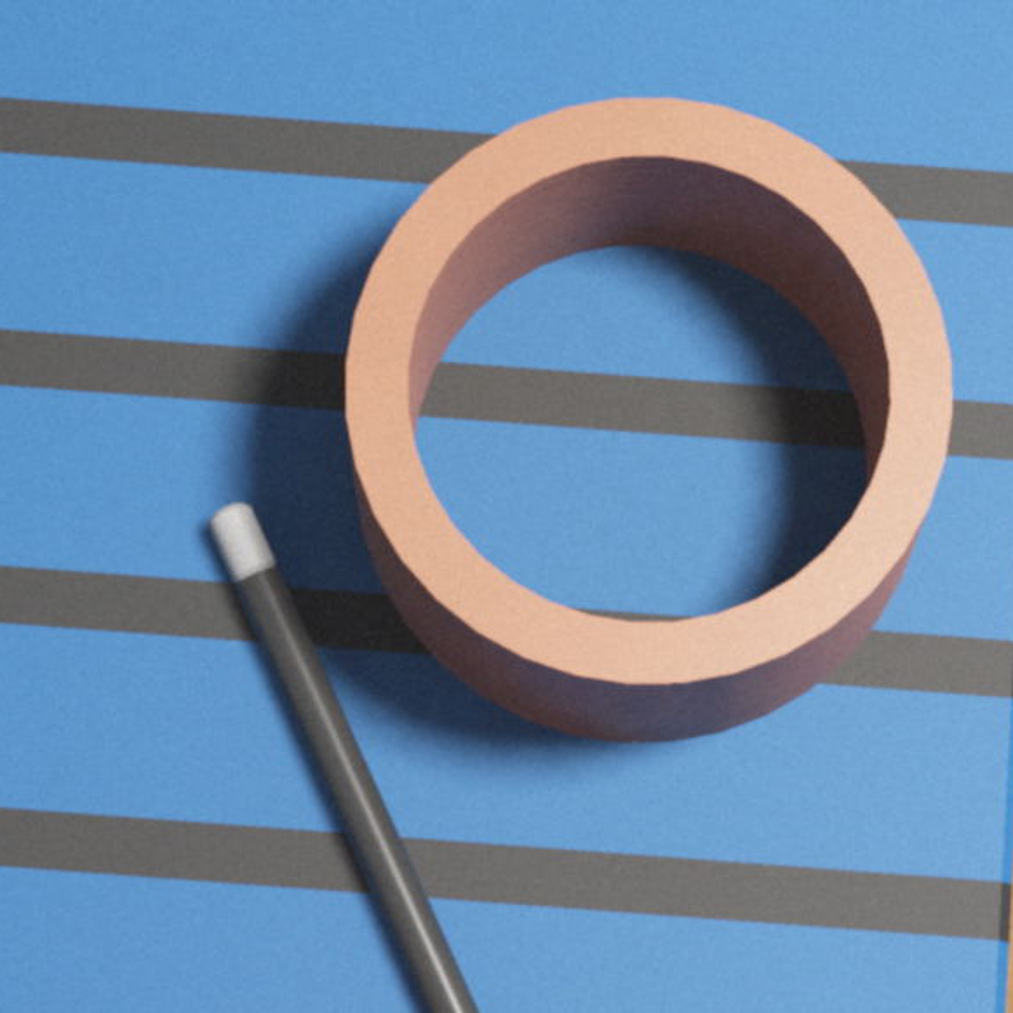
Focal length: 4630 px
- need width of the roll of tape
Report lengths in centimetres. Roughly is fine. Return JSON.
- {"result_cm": 9}
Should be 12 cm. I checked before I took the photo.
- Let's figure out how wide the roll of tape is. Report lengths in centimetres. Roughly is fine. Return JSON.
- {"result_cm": 12}
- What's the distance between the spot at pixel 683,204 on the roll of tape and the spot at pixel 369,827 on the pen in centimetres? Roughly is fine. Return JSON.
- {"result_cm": 14}
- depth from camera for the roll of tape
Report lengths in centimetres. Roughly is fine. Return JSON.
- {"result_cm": 96}
